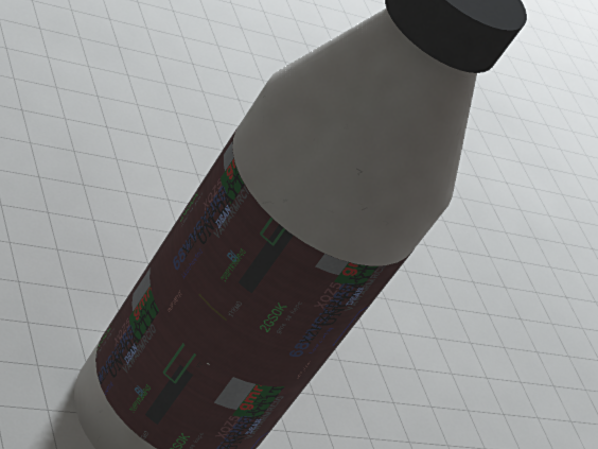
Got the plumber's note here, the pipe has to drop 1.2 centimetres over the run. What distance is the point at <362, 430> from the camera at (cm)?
47.8 cm
